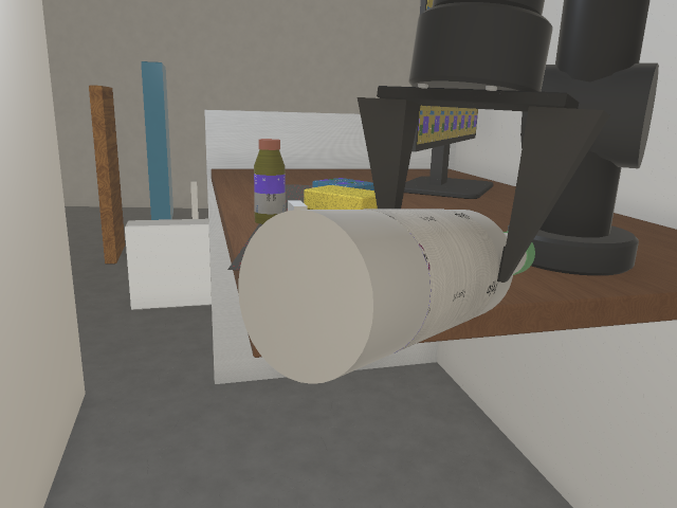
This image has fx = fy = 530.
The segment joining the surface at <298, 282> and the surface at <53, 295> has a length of 115.2 cm.
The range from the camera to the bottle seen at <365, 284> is 16.6 cm.
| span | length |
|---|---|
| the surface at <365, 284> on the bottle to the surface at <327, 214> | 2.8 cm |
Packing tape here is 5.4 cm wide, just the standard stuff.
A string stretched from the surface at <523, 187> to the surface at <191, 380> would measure 140.9 cm.
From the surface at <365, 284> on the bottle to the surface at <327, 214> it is 2.8 cm.
